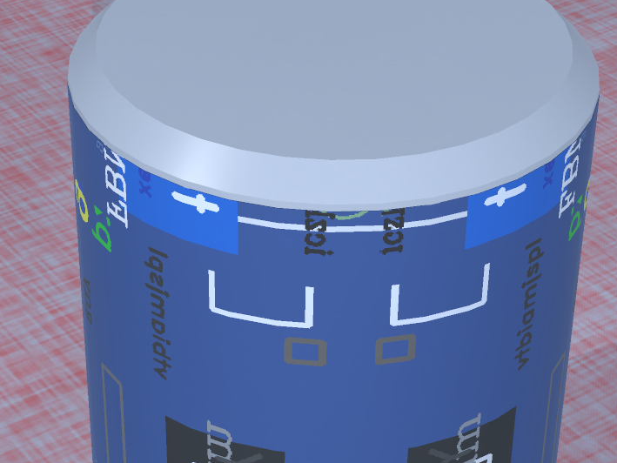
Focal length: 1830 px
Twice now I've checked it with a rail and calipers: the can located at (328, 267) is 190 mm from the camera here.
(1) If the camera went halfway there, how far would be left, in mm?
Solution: 95 mm.
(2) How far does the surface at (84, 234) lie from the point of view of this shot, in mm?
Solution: 211 mm.
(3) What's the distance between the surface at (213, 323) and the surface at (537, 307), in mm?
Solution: 37 mm.
